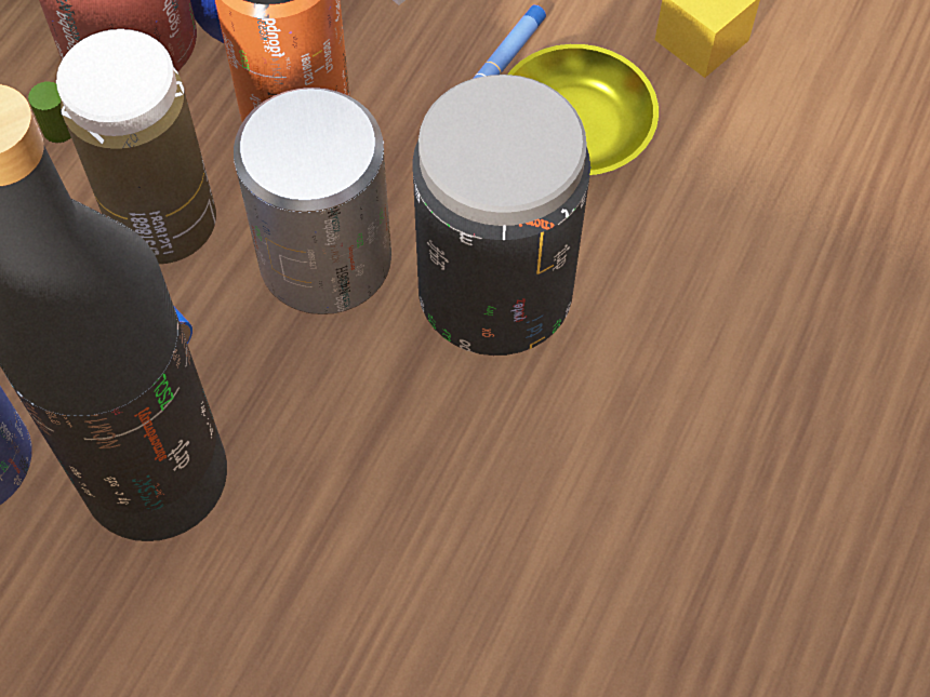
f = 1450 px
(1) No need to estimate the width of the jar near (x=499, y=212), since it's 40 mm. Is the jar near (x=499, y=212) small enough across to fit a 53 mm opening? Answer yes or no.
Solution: Yes.
